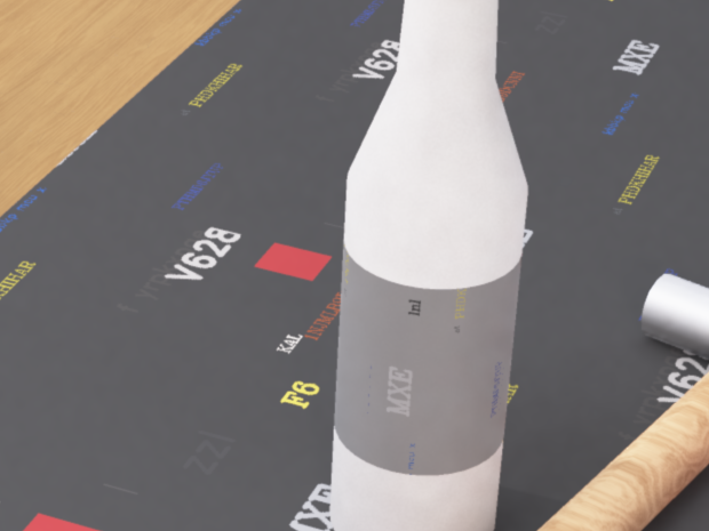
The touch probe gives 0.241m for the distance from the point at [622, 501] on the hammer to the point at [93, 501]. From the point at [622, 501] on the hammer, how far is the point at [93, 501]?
0.241m.
